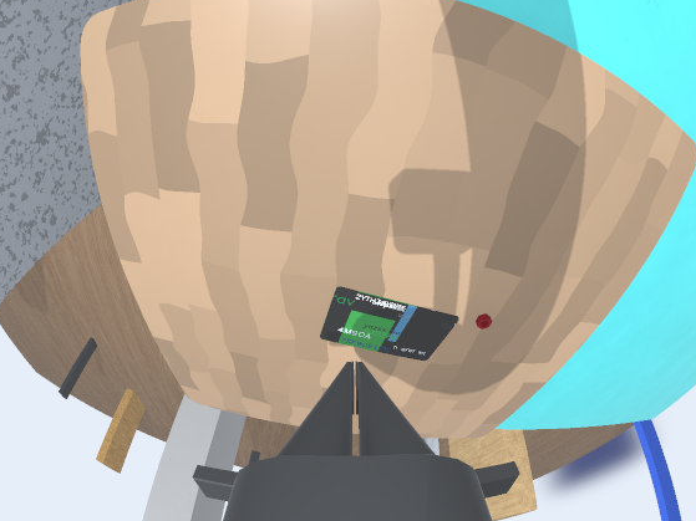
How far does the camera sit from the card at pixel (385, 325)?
Around 20.1 cm

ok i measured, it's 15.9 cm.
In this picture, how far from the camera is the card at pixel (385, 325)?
15.9 cm

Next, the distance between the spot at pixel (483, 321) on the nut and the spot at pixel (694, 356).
Around 35.6 cm

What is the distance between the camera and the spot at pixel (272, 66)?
Around 8.9 cm

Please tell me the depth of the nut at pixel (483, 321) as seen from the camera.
Around 14.8 cm

